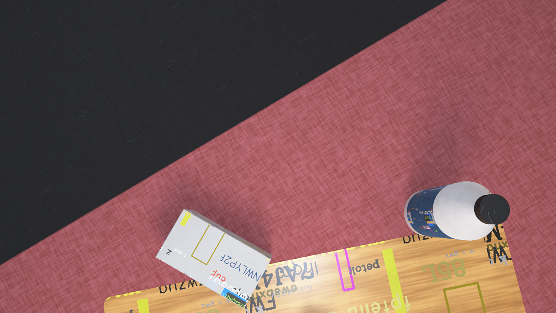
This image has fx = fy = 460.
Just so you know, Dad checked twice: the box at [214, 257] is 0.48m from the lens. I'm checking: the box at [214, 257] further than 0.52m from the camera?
Nope.
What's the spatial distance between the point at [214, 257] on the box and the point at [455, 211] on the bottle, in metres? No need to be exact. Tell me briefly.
Straight line: 0.24m.
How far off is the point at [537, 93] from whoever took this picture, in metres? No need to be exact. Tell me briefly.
Depth: 0.57m.
